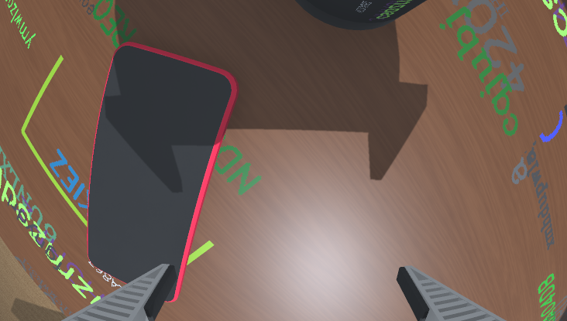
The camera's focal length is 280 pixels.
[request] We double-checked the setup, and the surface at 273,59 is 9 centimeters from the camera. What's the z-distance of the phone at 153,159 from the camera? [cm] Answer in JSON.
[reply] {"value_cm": 9.4}
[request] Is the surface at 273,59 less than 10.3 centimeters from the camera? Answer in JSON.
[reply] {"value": true}
